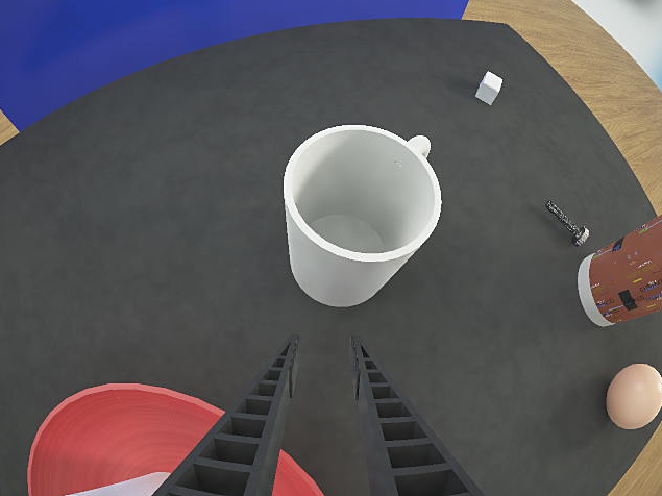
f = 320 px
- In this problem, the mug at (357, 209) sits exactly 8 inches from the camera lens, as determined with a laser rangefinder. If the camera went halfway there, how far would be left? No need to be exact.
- 4 inches
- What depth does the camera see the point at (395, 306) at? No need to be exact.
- 8 inches
